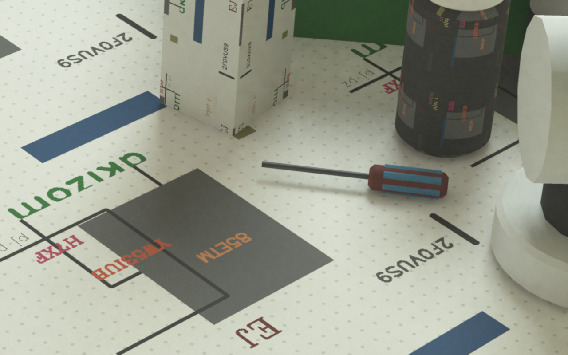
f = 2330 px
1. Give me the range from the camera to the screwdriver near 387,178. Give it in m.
1.58 metres
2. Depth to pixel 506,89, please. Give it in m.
1.71 metres
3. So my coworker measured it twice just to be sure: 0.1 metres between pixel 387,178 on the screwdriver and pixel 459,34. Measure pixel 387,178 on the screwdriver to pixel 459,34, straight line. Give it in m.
0.1 metres
